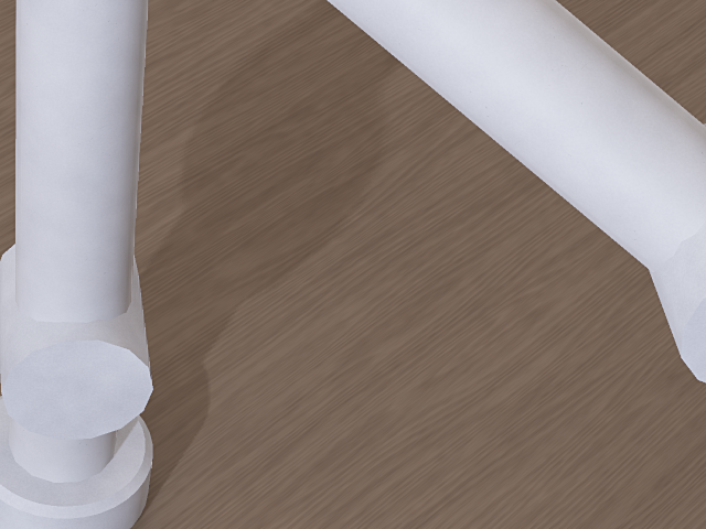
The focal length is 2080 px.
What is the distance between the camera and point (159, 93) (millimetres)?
1244 mm

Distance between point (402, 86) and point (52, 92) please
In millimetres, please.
495 mm

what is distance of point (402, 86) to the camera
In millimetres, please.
1284 mm

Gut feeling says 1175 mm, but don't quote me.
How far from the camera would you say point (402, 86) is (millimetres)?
1284 mm

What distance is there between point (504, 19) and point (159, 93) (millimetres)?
562 mm

